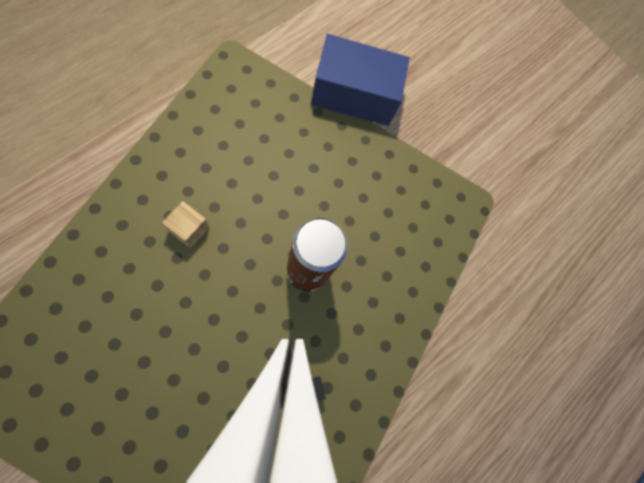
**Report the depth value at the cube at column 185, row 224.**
0.479 metres.

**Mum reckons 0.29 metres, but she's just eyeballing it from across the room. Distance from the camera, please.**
0.479 metres.

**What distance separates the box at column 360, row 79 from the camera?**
0.531 metres.

